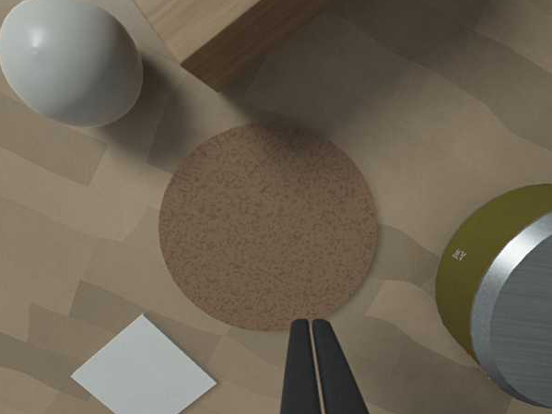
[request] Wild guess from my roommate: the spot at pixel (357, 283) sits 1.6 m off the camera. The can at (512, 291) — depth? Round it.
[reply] approximately 0.11 m
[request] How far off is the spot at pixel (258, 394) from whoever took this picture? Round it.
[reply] approximately 0.16 m
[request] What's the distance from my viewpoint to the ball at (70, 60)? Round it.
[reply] approximately 0.09 m
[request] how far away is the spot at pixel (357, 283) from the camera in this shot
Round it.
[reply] approximately 0.14 m
